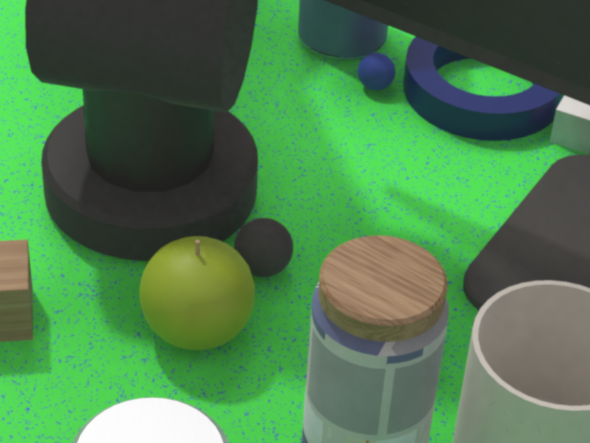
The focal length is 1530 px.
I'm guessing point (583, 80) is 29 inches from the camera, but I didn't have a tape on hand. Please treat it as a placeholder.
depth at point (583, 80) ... 35 inches
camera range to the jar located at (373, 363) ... 29 inches
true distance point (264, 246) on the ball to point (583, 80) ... 8 inches
